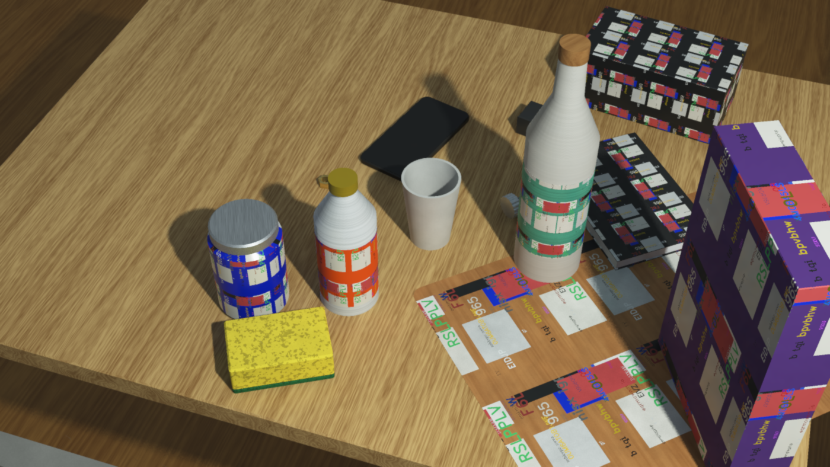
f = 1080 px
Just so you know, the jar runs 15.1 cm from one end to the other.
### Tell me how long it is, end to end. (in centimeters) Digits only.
15.1

